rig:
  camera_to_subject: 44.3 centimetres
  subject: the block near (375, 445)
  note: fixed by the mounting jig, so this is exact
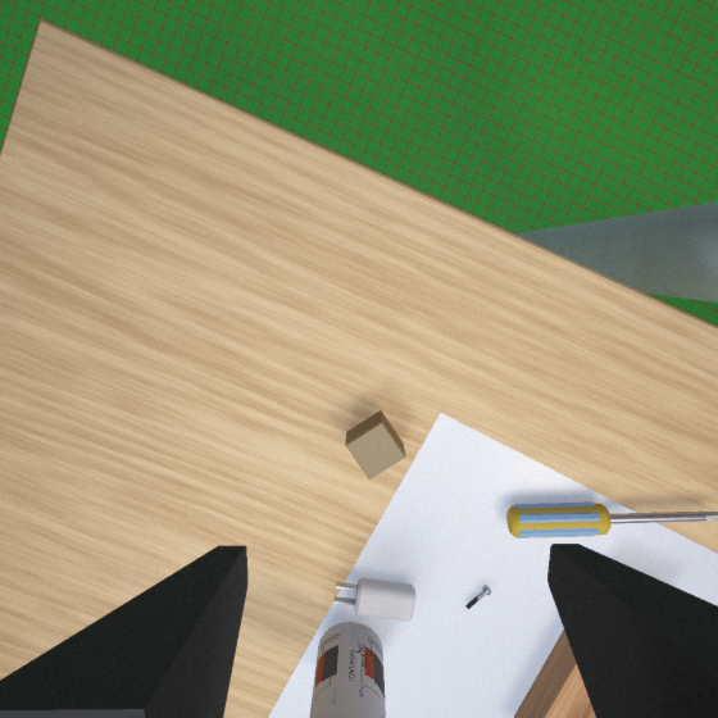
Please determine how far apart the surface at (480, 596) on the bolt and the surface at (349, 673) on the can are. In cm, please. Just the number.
13.6
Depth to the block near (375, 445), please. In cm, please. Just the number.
44.3
